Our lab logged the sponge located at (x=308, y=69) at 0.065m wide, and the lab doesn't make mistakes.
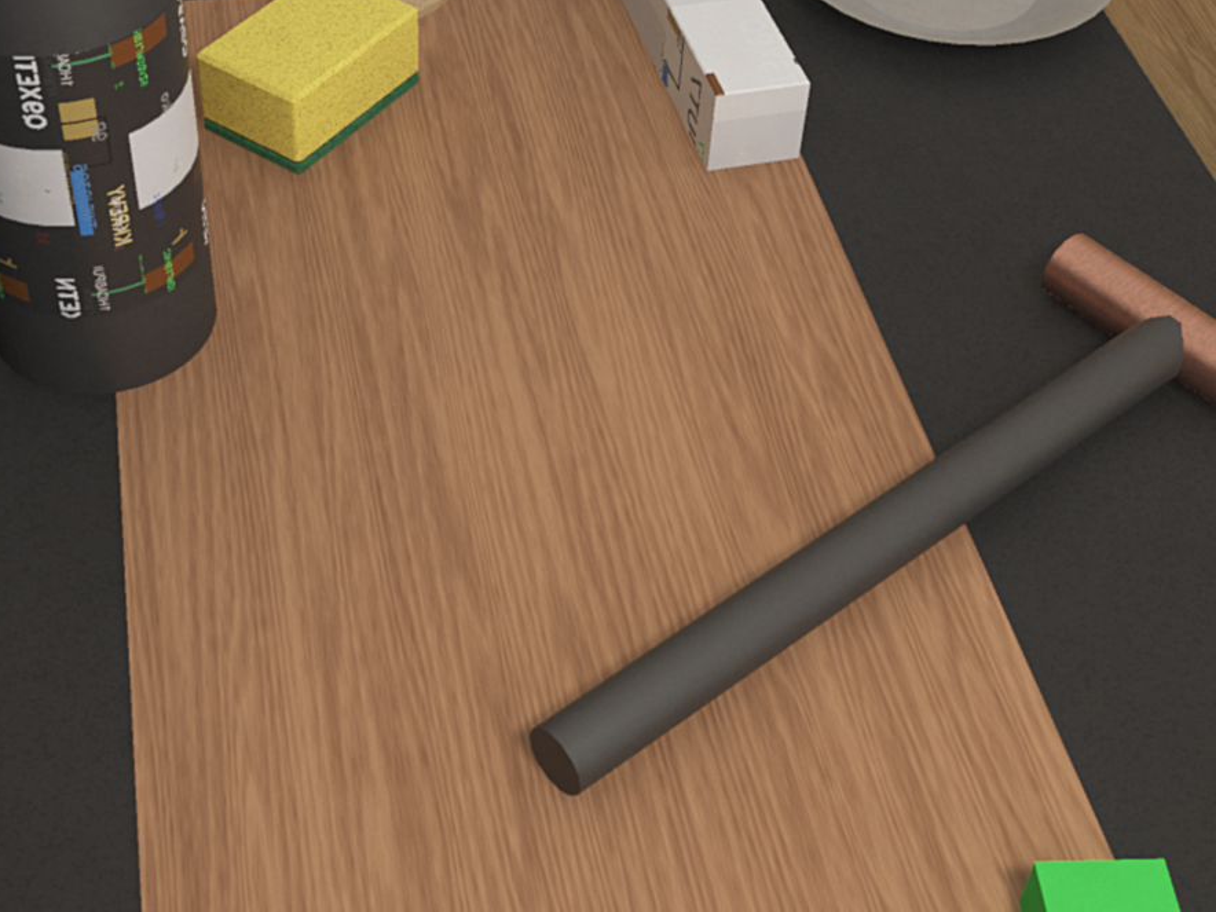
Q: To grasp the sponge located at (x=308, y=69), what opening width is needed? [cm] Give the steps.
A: Physical span = 6.5 cm, as given
No estimate is needed, so the answer is 6.5 cm.
